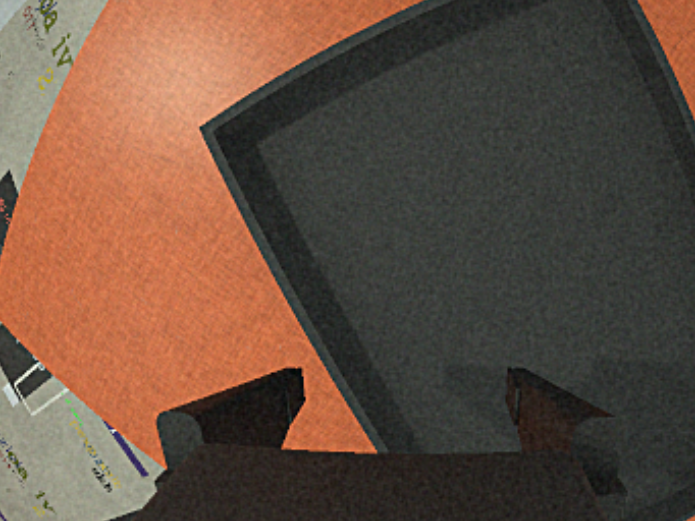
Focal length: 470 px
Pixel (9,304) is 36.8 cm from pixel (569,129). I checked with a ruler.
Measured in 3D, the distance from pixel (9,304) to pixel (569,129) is 36.8 cm.
